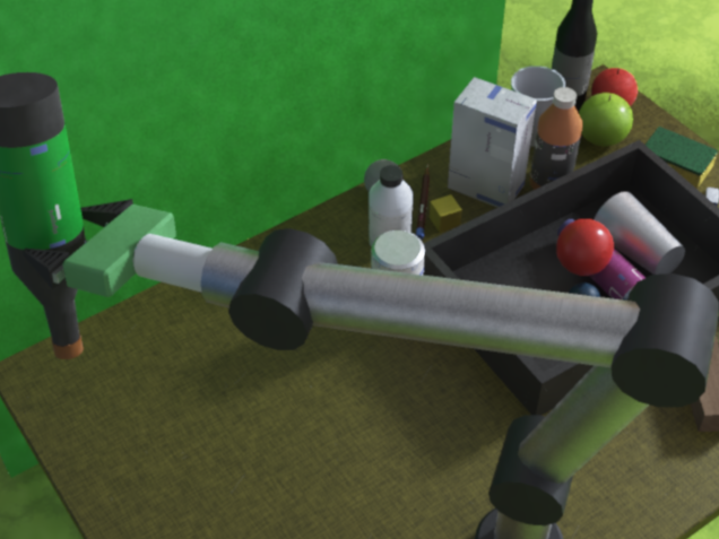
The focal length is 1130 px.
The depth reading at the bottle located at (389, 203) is 1.5 m.
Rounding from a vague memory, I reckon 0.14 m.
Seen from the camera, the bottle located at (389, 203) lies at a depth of 1.5 m.
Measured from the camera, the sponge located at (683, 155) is 1.65 m away.
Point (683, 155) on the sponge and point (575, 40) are 0.23 m apart.
